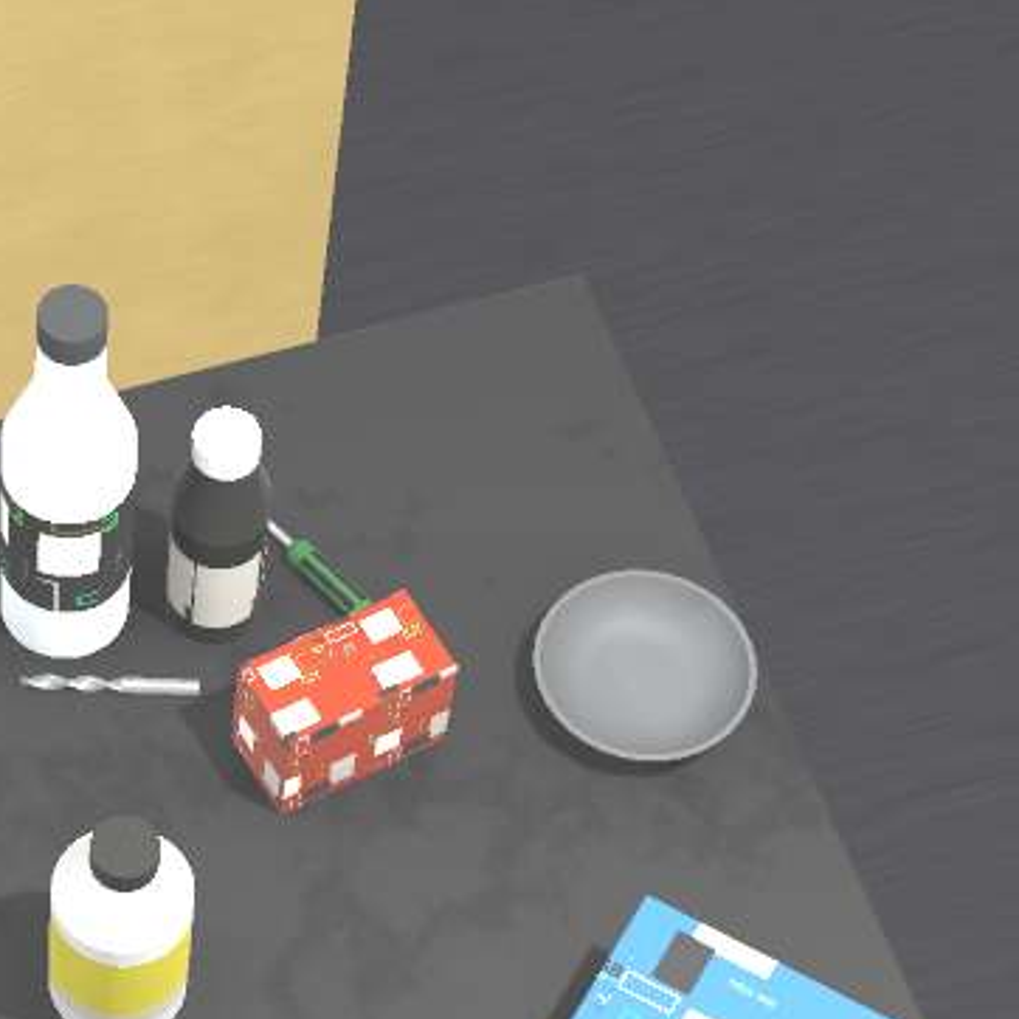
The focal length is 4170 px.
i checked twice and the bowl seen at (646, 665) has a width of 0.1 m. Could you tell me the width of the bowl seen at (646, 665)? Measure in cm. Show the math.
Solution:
True span = 10.0 cm (given)
Answer: 10.0 cm
